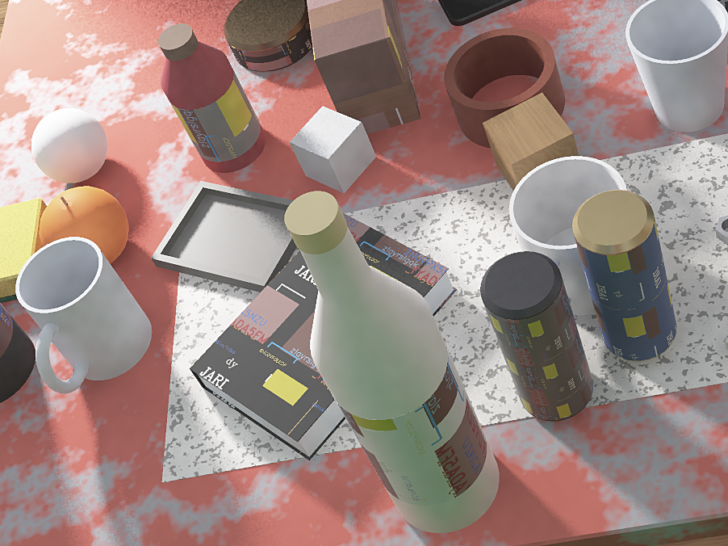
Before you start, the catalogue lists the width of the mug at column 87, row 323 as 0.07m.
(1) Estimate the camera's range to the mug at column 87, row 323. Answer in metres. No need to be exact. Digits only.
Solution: 0.99
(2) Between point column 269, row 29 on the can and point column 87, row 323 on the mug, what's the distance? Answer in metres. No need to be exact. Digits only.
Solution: 0.33
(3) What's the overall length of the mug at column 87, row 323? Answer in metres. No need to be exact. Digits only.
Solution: 0.11
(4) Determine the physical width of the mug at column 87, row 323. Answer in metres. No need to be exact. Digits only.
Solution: 0.07
